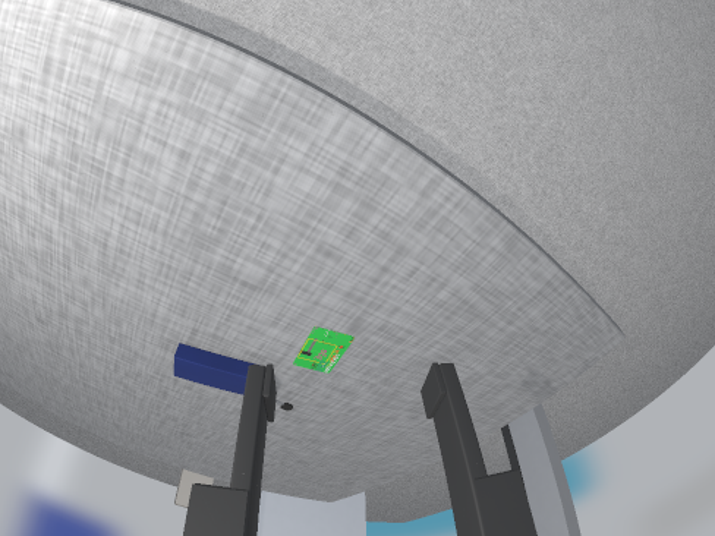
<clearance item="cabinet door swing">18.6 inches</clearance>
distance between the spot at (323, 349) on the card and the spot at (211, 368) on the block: 5.9 inches
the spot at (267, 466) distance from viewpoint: 28.1 inches
